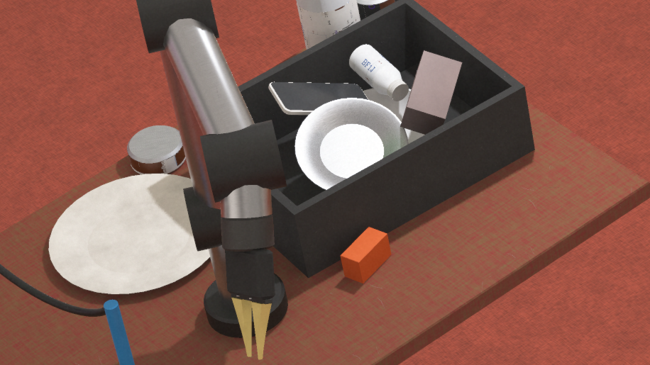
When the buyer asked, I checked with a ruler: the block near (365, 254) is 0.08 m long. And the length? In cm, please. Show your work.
True size ~ 8.0 cm (as stated)
There's nothing to calculate: the length is 8.0 cm.
